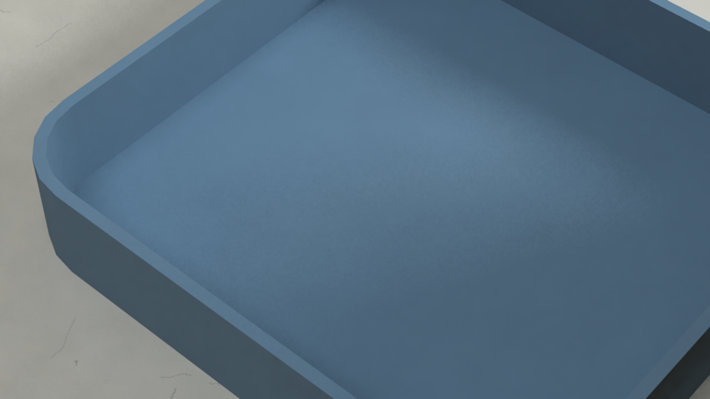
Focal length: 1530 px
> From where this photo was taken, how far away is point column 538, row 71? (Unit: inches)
roughly 32.5 inches
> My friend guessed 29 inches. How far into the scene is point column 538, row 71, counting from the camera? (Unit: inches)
roughly 32.5 inches
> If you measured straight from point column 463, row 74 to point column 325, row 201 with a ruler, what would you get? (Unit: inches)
roughly 4.6 inches
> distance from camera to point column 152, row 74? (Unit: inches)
roughly 30.3 inches
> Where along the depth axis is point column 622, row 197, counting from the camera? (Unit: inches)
roughly 30.1 inches
